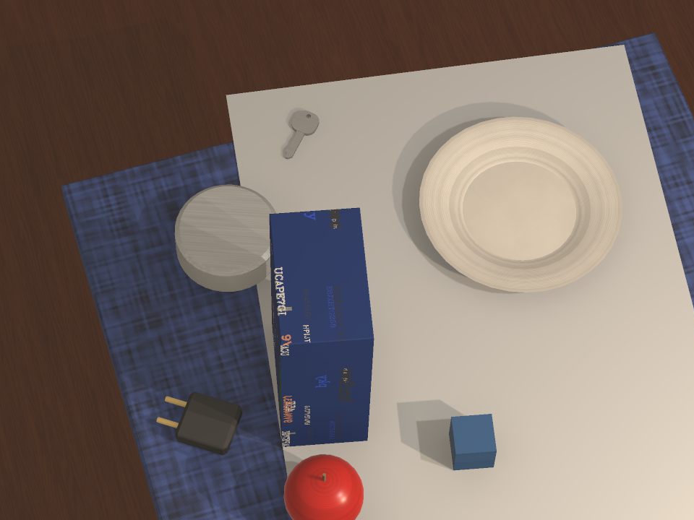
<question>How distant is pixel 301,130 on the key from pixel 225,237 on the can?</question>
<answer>0.5 ft.</answer>
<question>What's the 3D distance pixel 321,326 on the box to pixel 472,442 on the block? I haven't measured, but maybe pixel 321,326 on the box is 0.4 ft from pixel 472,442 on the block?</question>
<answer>0.6 ft.</answer>
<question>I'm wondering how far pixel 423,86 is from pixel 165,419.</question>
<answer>1.2 ft.</answer>
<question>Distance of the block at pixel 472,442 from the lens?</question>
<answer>5.7 ft.</answer>
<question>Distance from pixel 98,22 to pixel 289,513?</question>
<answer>4.5 ft.</answer>
